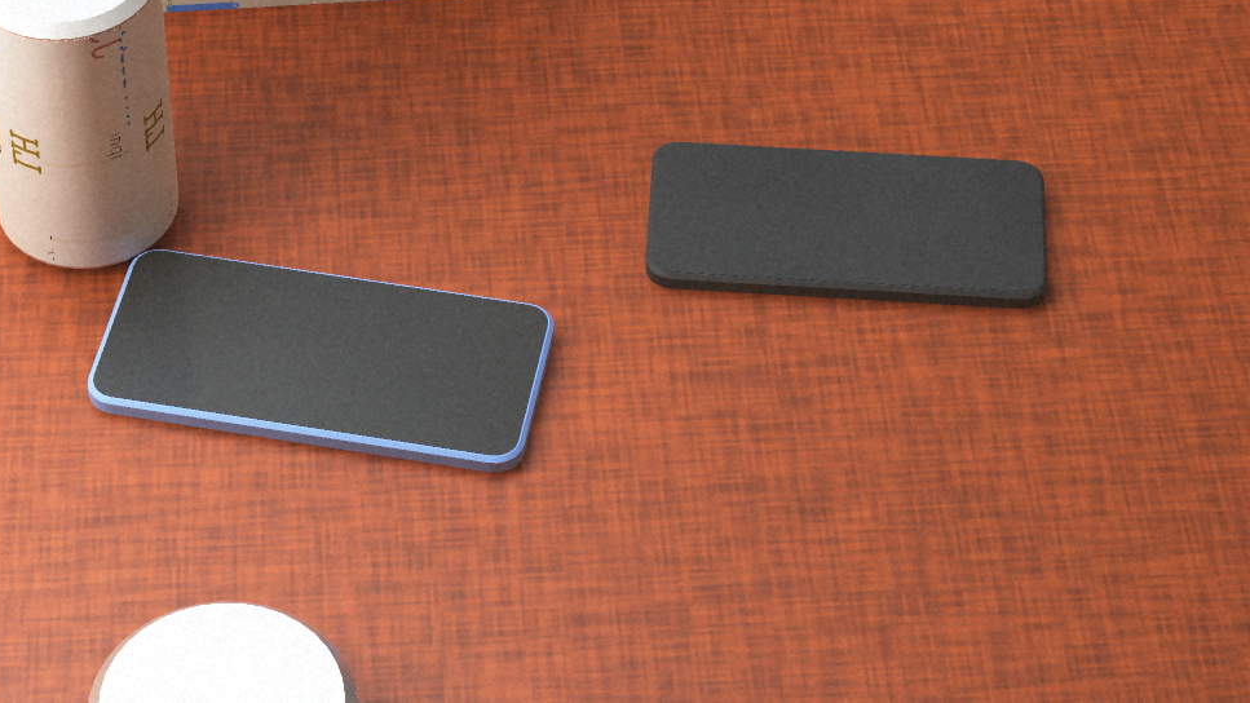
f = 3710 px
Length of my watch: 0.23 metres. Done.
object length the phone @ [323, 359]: 0.15 metres
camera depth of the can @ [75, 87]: 1.27 metres
